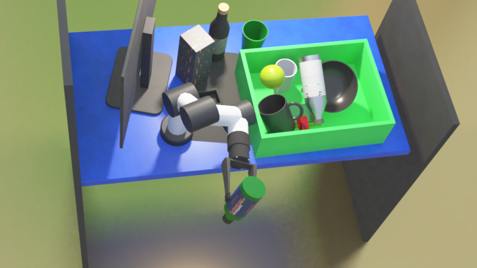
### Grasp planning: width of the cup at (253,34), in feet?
0.3 feet.

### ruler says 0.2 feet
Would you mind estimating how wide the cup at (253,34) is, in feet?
0.2 feet.

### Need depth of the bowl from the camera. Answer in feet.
5.8 feet.

